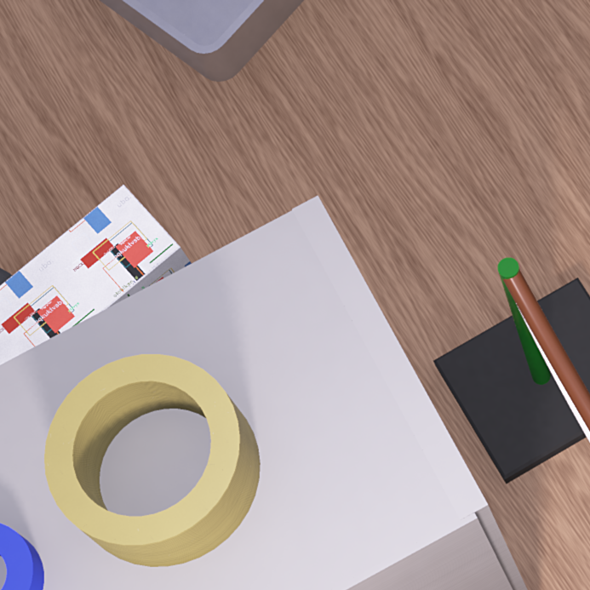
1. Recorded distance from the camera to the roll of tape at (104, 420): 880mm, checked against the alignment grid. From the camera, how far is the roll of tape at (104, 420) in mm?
880mm.
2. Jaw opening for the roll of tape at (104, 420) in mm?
92mm.
